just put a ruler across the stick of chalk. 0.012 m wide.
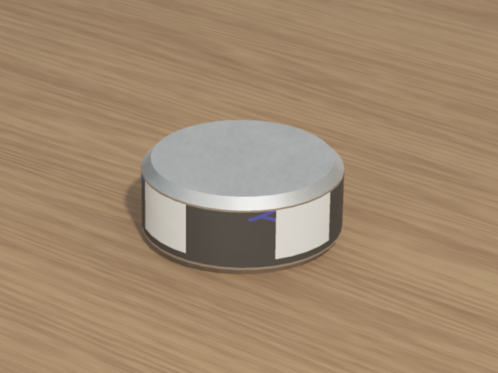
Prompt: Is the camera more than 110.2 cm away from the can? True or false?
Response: False

